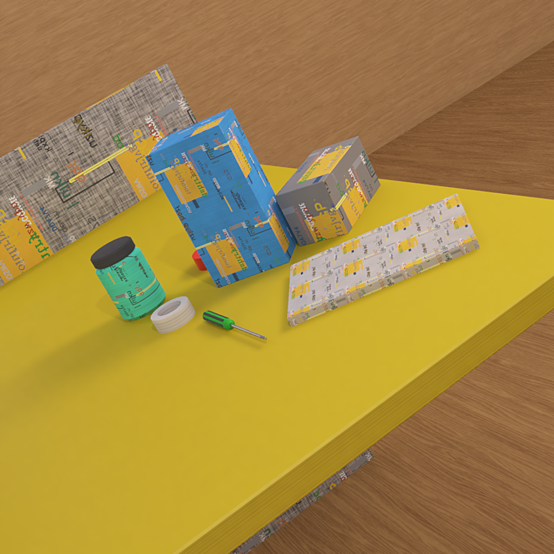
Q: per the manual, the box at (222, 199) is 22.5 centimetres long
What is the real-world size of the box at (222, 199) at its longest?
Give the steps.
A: Real size = 22.5 cm (given)
Answer: 22.5 cm
